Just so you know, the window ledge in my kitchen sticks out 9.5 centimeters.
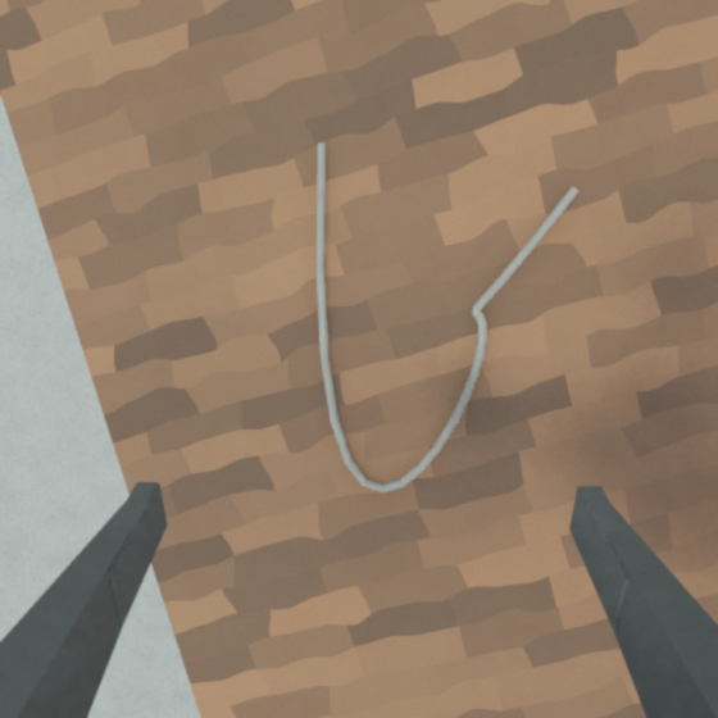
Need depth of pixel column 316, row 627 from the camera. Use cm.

42.1 centimeters.

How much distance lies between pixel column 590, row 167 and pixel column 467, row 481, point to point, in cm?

21.6 centimeters.

